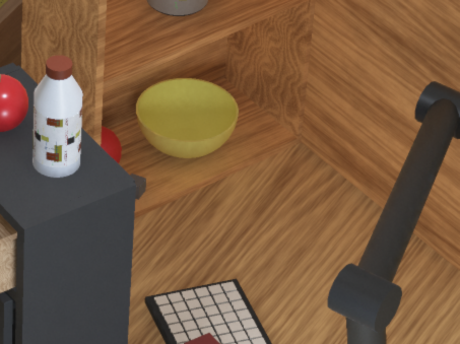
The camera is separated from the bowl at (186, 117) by 4.12 meters.
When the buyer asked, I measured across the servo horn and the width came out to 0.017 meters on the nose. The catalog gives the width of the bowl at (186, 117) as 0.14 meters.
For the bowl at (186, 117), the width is 0.14 meters.
